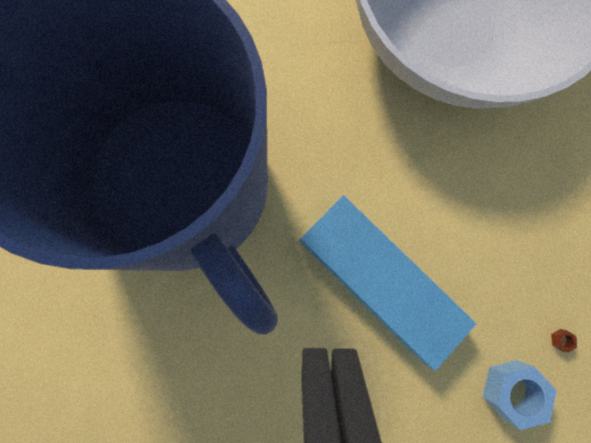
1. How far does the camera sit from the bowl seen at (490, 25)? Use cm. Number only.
22.3
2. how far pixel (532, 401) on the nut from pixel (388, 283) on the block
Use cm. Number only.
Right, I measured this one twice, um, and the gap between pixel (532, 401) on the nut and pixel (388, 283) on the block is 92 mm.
9.2
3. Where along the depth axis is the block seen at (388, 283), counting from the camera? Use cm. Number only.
18.9
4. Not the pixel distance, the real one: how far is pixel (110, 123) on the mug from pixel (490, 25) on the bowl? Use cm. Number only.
21
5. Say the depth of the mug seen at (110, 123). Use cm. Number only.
19.5
